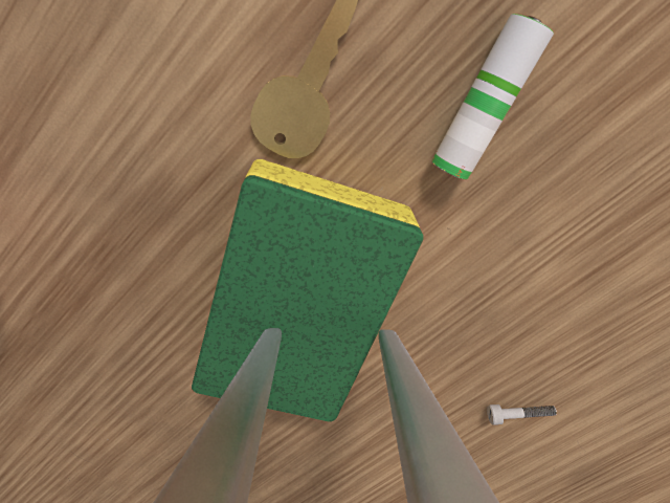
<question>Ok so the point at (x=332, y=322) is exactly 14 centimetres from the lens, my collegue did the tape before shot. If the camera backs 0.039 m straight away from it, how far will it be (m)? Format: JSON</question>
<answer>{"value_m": 0.179}</answer>
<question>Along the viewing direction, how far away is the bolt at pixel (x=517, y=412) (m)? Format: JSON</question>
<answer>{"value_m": 0.187}</answer>
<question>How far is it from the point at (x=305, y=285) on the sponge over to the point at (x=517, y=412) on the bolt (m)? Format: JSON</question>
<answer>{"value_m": 0.121}</answer>
